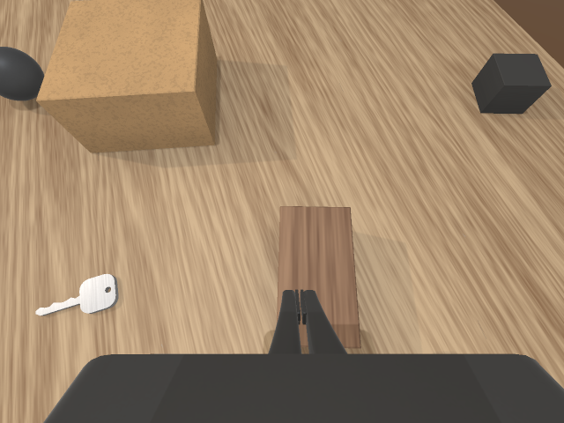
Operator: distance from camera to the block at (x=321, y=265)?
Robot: 166 millimetres
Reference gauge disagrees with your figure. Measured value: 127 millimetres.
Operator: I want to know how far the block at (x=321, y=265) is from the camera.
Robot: 127 millimetres
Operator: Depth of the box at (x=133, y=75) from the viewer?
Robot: 151 millimetres
